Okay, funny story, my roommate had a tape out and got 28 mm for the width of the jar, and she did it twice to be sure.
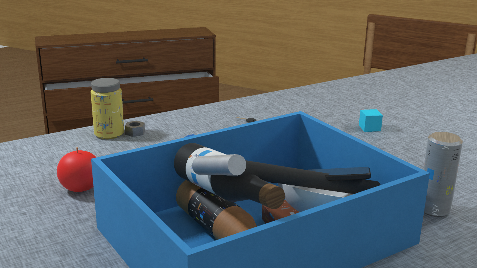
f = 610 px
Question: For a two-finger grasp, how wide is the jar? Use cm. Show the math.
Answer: Actual size = 2.8 cm (as stated)
There's nothing to calculate: the width is 2.8 cm.
